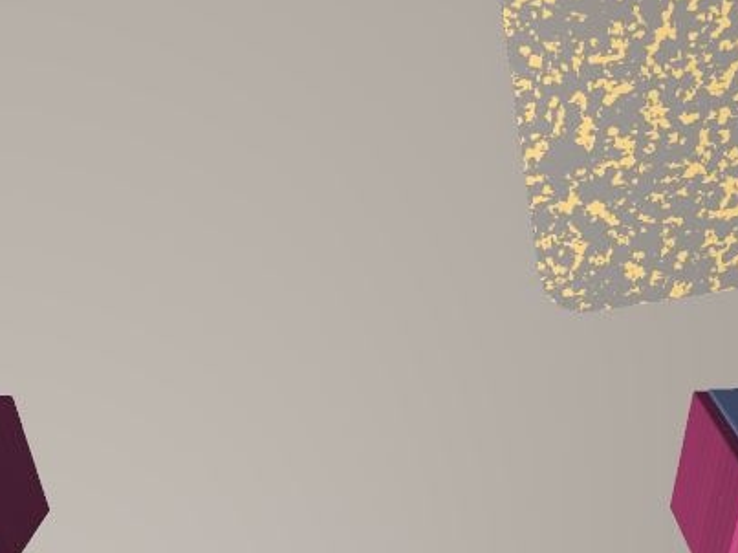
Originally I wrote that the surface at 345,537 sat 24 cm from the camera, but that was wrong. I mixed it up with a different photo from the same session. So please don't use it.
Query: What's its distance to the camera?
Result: 27.1 cm
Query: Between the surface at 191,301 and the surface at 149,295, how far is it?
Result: 1.4 cm
